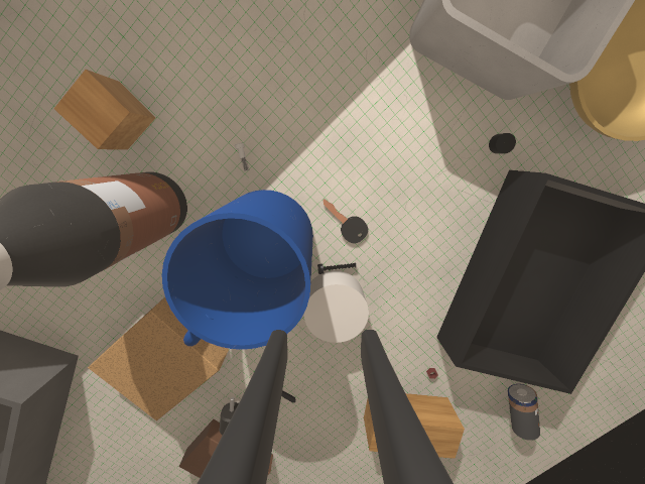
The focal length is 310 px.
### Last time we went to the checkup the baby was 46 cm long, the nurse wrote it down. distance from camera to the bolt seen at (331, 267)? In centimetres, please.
approx. 28.7 cm

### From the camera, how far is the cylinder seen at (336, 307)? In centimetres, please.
approx. 26.9 cm

